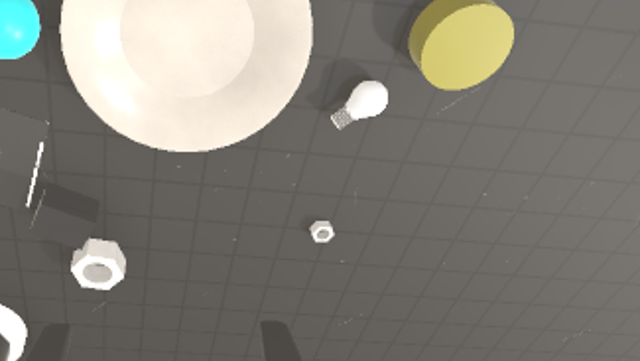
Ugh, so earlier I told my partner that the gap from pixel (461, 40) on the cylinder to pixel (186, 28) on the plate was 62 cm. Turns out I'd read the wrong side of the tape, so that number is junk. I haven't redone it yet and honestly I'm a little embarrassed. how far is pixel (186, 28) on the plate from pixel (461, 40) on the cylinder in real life 16.2 cm
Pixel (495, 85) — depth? 39.9 cm
